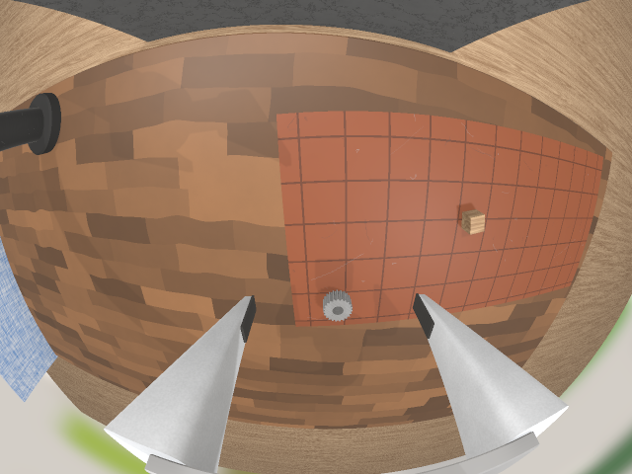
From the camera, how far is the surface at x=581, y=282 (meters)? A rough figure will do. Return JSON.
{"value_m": 1.24}
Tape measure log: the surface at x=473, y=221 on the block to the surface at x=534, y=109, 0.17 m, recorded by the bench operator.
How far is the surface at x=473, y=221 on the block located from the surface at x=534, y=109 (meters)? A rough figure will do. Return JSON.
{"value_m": 0.17}
